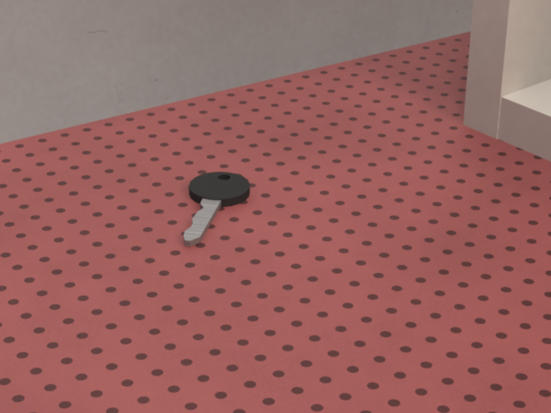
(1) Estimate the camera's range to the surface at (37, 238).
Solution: ~0.394m
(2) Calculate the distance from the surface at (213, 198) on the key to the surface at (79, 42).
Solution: ~0.303m
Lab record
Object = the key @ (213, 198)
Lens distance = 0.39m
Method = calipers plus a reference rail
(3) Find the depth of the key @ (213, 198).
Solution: 0.39m
